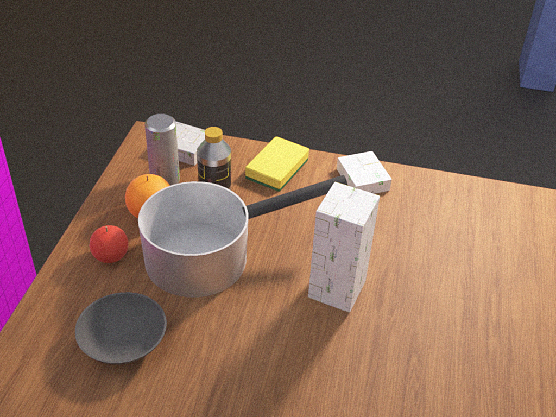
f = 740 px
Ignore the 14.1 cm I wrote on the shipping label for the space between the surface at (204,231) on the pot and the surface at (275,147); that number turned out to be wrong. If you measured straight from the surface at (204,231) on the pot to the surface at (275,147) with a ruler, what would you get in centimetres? 24 cm.
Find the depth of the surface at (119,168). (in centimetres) 138.3 cm.
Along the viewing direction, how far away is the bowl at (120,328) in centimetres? 109.8 cm.
